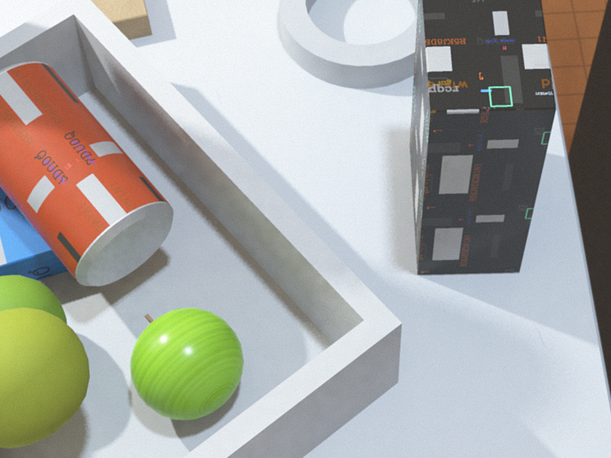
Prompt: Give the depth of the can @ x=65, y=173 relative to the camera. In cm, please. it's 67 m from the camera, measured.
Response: 67 m can't be right. It looks like about 67 centimetres.

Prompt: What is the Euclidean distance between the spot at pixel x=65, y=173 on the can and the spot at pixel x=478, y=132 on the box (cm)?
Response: 22.3 centimetres.

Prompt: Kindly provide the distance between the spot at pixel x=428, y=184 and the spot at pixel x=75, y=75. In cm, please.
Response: 26.6 centimetres.

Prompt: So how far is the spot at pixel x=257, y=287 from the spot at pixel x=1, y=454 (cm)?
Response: 17.2 centimetres.

